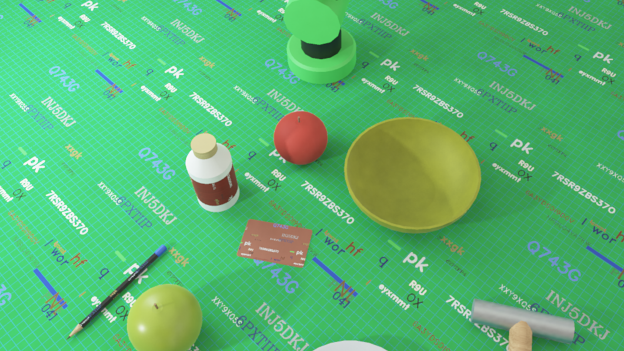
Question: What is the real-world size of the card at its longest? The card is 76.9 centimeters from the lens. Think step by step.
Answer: Distance from the camera = 76.9 cm (as stated)
Edge pixels: (242, 237), (307, 249)
Size in pixels = √((307 − 242)² + (249 − 237)²) = 66 px
Focal length ≈ 610 px
Real size = distance from the camera × size in pixels ÷ focal length = 76.9 × 66 ÷ 610 = 8.3 cm
